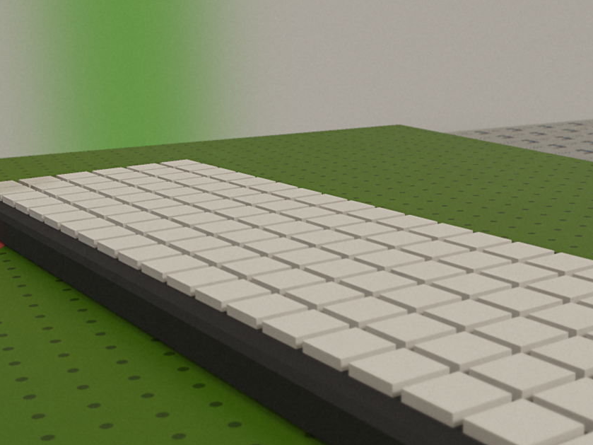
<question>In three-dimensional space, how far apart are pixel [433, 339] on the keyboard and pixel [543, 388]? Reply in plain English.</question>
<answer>That's roughly 38 mm.</answer>
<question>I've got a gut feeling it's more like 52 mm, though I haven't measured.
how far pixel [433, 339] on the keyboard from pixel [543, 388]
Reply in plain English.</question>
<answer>I get 38 mm.</answer>
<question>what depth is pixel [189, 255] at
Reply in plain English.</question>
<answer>Approximately 325 mm.</answer>
